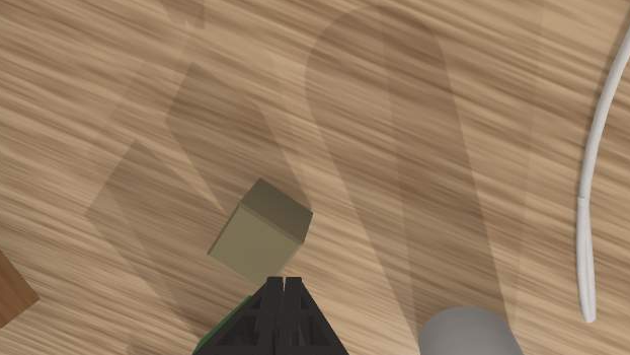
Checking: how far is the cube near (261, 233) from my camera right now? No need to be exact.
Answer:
Around 15 cm.
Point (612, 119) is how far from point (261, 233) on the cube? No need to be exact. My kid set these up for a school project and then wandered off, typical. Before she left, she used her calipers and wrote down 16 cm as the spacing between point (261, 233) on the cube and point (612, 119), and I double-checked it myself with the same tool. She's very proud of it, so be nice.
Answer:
16 cm.
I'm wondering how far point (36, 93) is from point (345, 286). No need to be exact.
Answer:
Around 20 cm.
